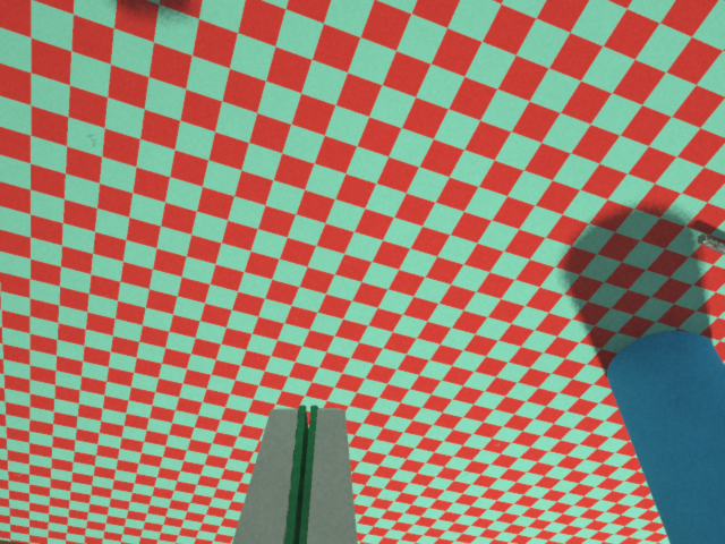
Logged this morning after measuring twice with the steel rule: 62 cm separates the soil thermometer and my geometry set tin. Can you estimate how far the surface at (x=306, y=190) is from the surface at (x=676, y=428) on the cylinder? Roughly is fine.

13 cm

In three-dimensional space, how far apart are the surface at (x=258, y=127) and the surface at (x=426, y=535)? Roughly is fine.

23 cm

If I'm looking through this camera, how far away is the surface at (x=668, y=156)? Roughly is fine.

15 cm

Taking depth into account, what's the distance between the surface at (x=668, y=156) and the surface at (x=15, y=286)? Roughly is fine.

19 cm

